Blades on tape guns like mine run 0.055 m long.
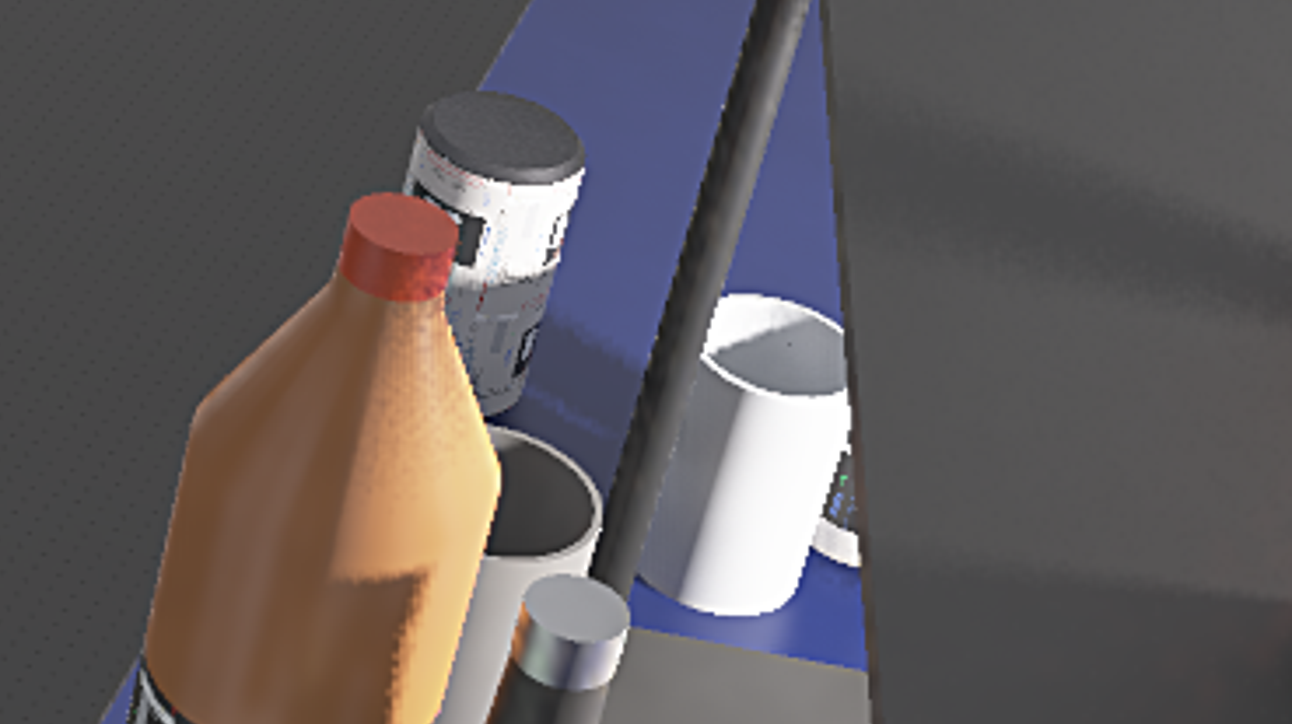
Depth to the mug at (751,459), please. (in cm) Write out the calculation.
True size ≈ 12.3 cm
Edges: (709, 608), (800, 307)
Apparent size = √((800 − 709)² + (608 − 307)²) = 314 px
Focal length ≈ 3610 px
Depth = focal length × true size / apparent size = 3610 × 12.3 / 314 = 141.4 cm
